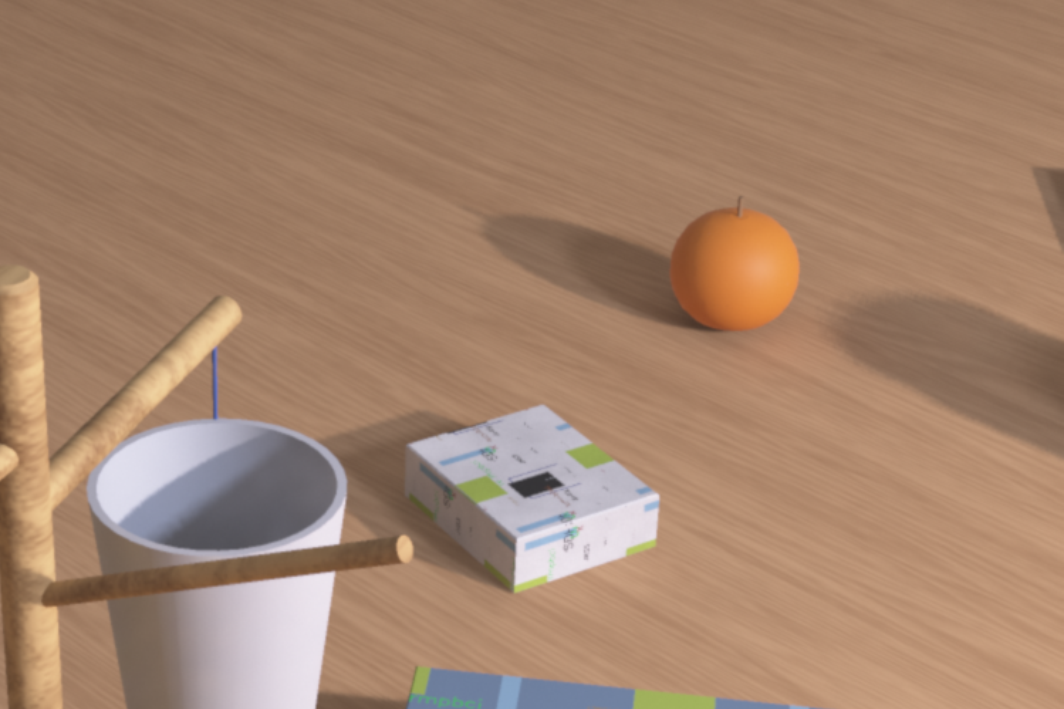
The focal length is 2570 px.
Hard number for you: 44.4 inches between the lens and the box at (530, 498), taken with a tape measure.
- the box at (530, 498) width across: 3.4 inches
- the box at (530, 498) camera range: 44.4 inches
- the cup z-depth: 32.2 inches
